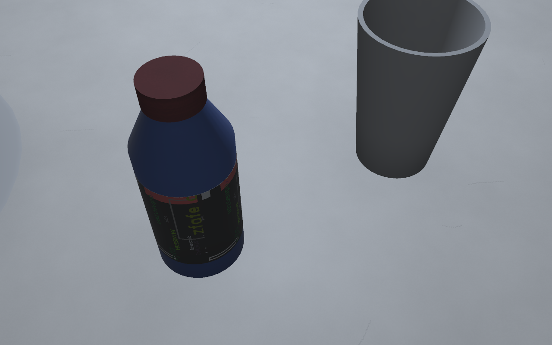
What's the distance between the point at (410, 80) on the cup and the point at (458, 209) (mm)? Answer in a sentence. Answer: Going straight from the point at (410, 80) on the cup to the point at (458, 209) covers 101 mm.
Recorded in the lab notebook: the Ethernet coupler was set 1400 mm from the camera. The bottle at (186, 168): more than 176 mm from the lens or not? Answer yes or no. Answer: yes
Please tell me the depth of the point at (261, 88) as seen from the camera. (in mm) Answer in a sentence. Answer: In camera coordinates, the point at (261, 88) has a depth of 410 mm.
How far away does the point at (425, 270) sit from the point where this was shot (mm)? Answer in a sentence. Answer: Measured from the camera, the point at (425, 270) is 299 mm away.
